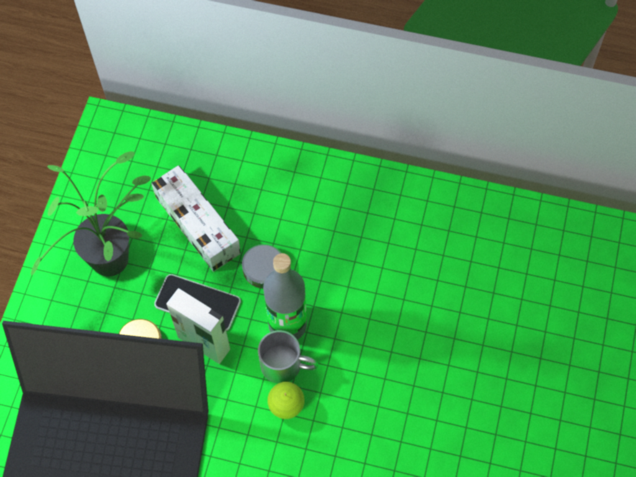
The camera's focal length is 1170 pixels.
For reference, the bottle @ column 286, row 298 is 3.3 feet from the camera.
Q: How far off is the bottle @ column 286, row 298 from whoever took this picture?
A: 3.3 feet
